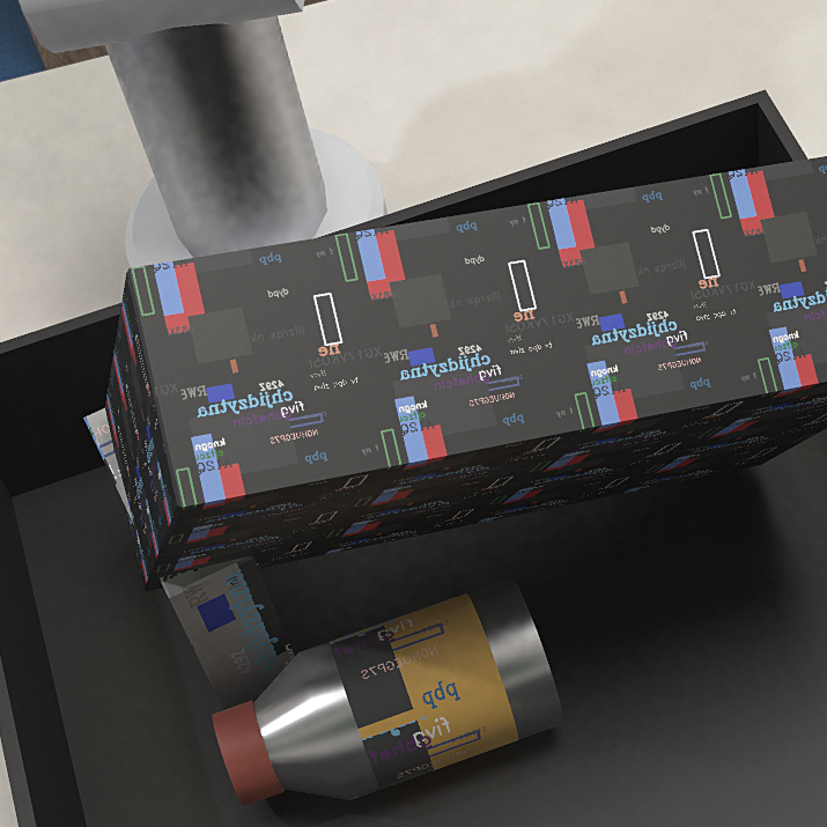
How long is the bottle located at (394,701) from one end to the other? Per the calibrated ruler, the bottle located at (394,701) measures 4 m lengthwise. It looks closer to 4 in, so I'd double-check that 4 m.
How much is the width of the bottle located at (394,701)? 1.9 in, roughly.
